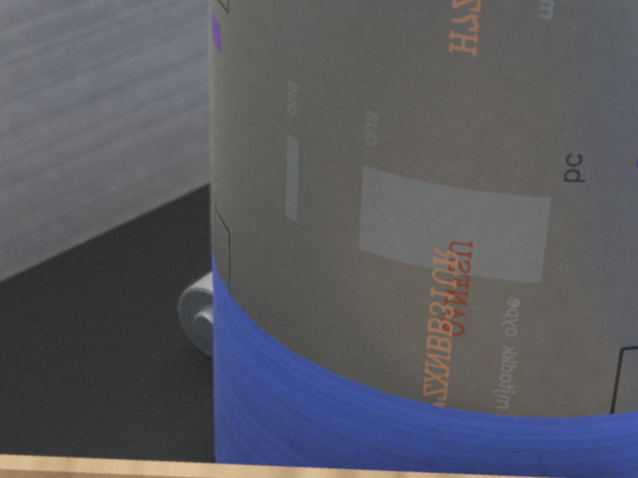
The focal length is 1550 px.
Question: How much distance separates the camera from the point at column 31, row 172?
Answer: About 11.4 in.

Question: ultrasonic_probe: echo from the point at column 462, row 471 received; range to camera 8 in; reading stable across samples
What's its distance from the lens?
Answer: Depth: 8 in.

